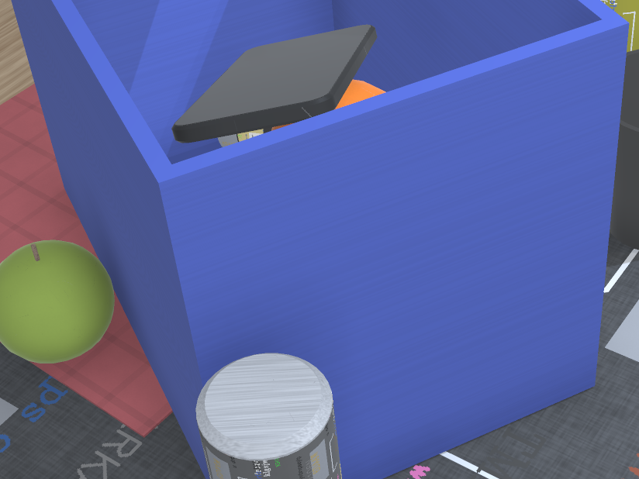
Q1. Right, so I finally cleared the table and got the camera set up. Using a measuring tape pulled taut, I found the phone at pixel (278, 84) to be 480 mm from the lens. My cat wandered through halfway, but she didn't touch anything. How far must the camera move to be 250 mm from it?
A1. That comes to 230 mm.

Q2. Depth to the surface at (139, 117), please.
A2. The surface at (139, 117) has a depth from the camera of 396 mm.

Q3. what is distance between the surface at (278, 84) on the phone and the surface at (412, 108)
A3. The distance from the surface at (278, 84) on the phone to the surface at (412, 108) is 98 mm.

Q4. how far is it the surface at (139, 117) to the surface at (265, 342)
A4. The segment joining the surface at (139, 117) and the surface at (265, 342) has a length of 92 mm.

